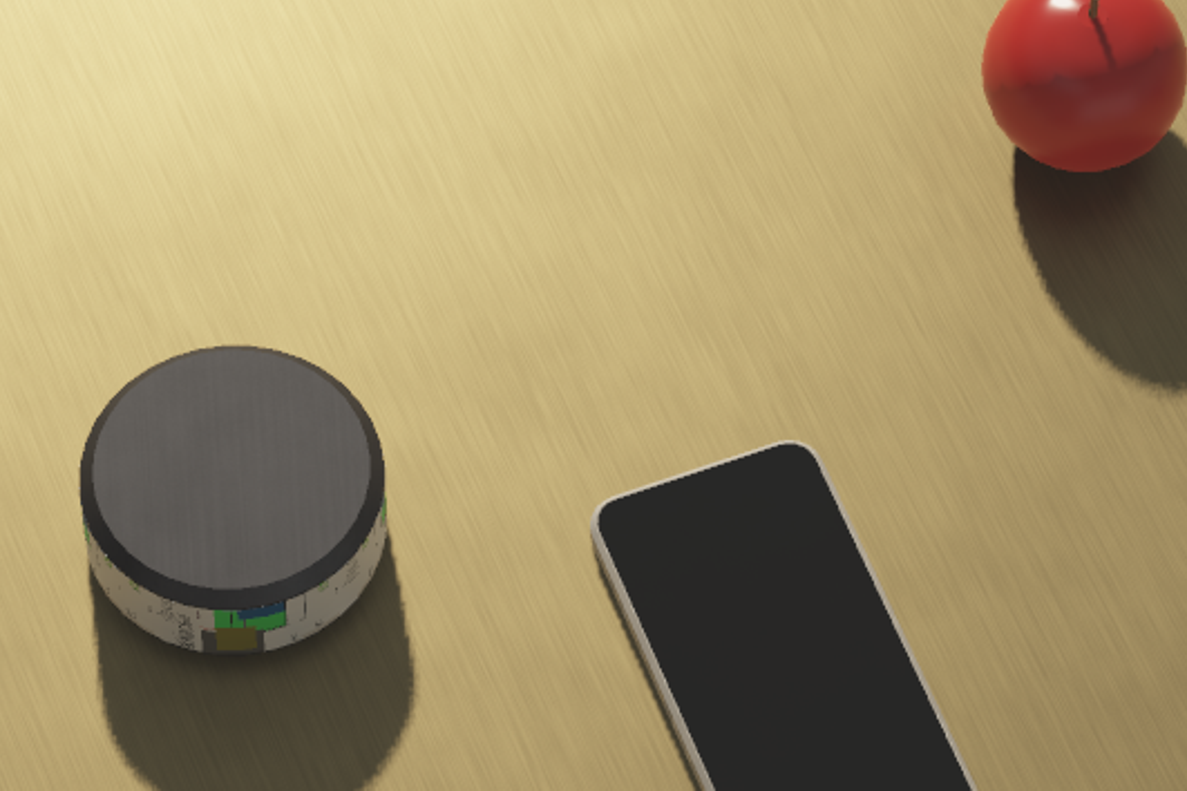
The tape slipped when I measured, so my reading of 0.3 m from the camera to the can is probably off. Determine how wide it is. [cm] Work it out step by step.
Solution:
Distance from the camera ≈ 168.1 cm
Endpoints: (81, 500), (385, 500)
Size in the image = 385 - 81 = 304 px
Focal length ≈ 6060 px
Actual size = distance from the camera × size in the image / focal length = 168.1 × 304 / 6060 = 8.4 cm
